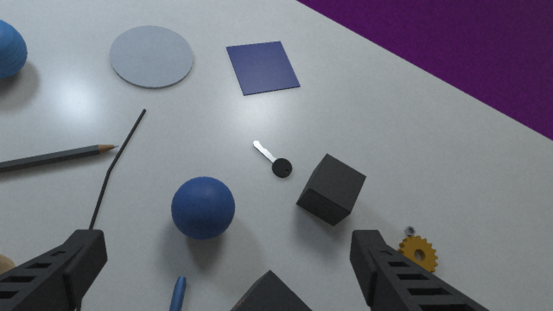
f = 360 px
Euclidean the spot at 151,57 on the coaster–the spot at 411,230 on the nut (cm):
34.4
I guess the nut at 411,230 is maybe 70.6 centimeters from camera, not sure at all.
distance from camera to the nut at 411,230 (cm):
37.9
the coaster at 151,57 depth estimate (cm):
40.2
